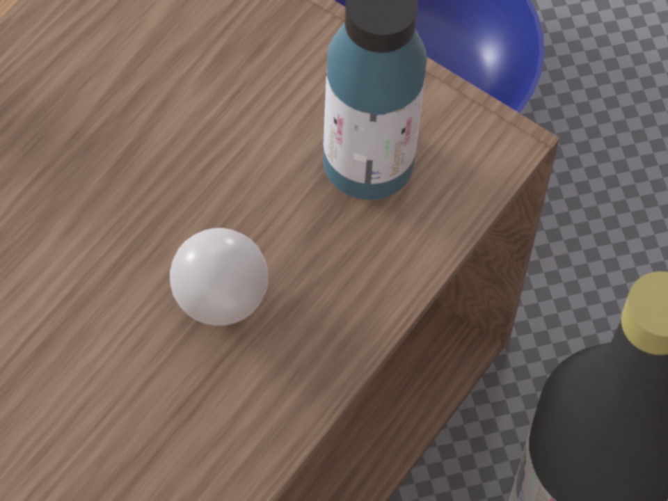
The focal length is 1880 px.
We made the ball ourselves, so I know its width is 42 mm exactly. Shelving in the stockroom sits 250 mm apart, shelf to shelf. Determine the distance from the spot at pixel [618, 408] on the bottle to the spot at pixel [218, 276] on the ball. 185 mm
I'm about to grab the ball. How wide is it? 42 mm
